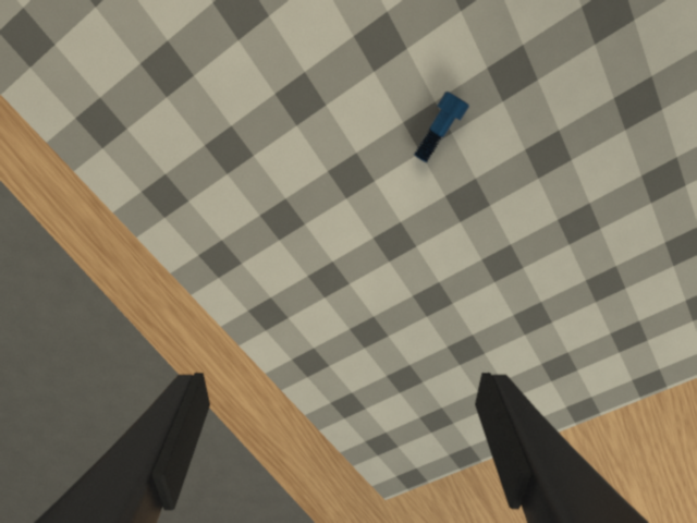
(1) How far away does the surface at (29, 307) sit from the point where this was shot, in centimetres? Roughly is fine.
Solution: That's 138 centimeters.
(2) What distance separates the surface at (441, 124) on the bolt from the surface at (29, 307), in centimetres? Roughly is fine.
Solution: Estimated: 161 centimeters.
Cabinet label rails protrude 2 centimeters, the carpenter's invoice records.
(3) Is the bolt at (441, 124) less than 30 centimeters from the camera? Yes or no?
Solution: yes
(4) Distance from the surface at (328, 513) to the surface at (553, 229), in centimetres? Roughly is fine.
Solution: My estimate is 26 centimeters.
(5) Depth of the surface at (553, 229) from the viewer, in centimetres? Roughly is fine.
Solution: Somewhere near 22 centimeters.
